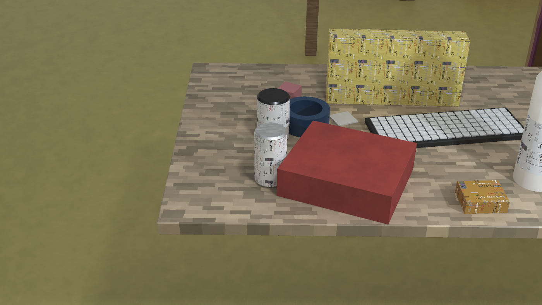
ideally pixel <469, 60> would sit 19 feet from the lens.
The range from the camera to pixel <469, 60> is 11.7 feet.
